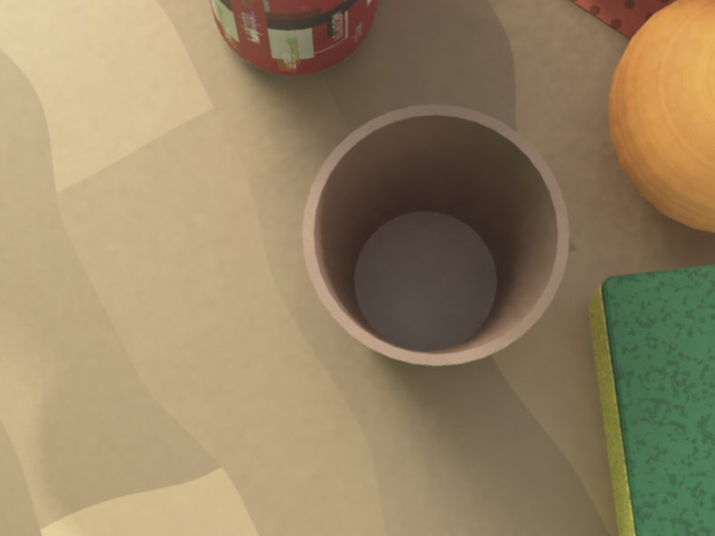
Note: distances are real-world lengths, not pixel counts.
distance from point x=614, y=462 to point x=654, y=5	148 millimeters
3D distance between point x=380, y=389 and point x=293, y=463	35 millimeters
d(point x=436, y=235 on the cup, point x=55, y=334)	121 millimeters
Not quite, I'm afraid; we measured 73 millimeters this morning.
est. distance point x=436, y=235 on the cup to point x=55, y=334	73 millimeters
